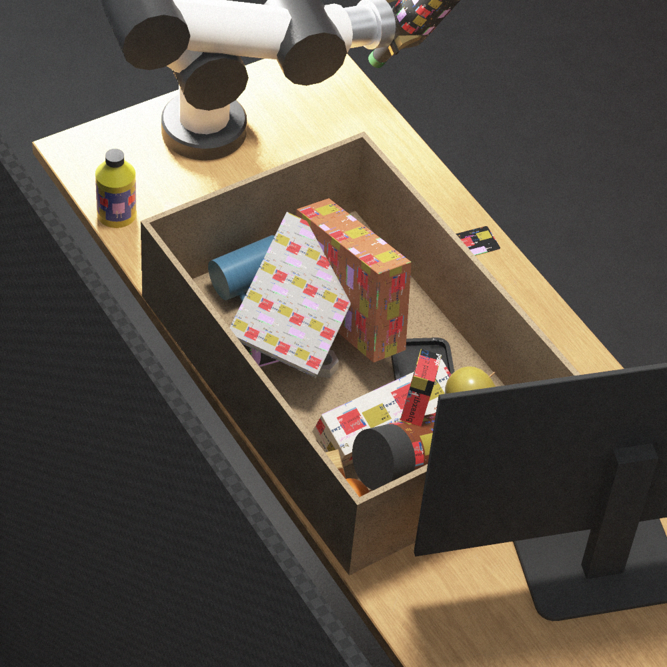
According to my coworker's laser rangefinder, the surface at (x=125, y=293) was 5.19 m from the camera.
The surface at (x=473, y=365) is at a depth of 3.67 m.
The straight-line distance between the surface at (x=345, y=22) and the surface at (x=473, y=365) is 0.73 m.
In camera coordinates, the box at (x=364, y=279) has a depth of 3.5 m.
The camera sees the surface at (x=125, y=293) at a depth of 5.19 m.
